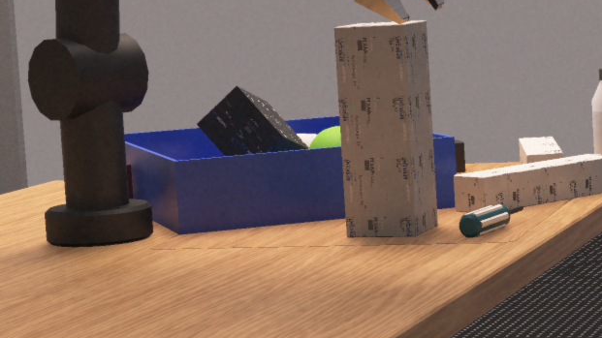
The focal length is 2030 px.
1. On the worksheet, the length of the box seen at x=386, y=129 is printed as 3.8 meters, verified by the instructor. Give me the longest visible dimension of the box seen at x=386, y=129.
About 0.21 meters, going by the photo. Is 3.8 meters a typo?
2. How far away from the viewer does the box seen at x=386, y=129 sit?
1.94 meters
